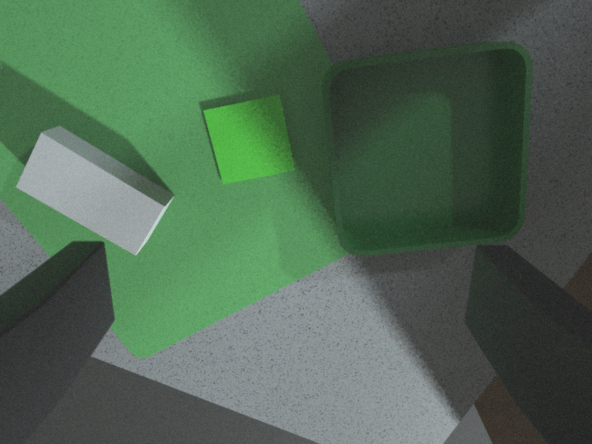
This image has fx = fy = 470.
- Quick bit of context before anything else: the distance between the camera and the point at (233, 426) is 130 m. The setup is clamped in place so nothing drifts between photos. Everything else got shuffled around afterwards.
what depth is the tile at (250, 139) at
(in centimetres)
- It's 33.7 centimetres away.
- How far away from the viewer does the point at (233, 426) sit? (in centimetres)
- I think there's been a mix-up: it looks like 125.8 centimetres, not 130 m.
